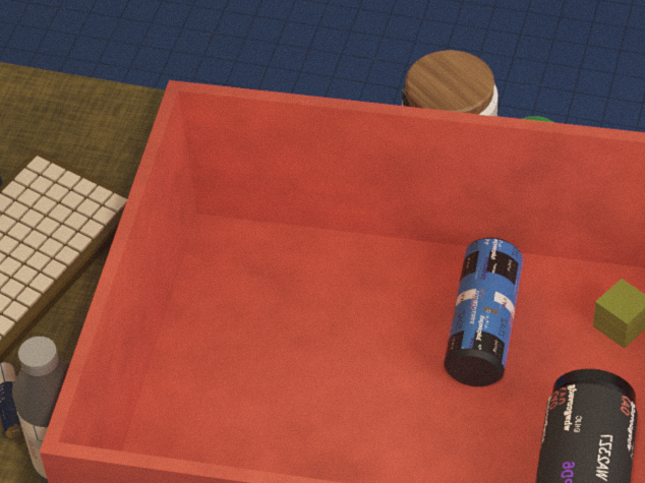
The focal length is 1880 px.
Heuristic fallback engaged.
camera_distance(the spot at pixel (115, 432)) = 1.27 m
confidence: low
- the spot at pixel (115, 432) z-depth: 1.6 m.
